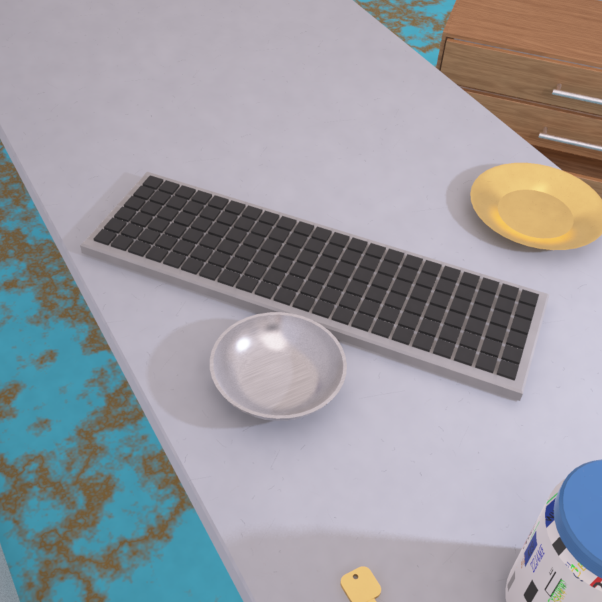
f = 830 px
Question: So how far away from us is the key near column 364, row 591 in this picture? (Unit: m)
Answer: 0.584m

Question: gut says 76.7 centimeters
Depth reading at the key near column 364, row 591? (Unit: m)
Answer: 0.584m

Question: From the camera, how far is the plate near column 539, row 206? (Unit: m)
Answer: 0.894m

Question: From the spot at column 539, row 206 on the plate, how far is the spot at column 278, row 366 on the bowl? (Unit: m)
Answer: 0.364m

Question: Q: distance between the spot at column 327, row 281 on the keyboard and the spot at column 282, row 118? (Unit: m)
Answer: 0.293m

